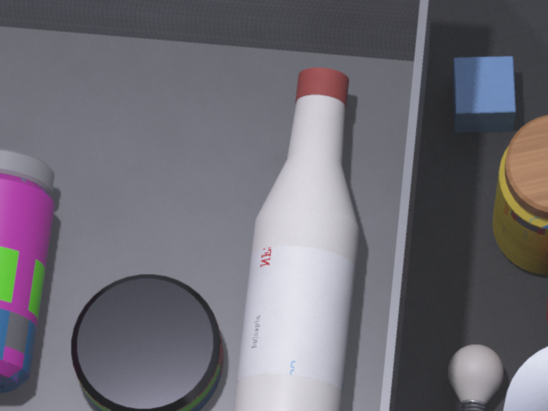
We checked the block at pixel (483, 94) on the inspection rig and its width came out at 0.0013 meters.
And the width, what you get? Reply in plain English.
That 0.0013 meters doesn't fit this picture. I'd estimate 0.04 meters.
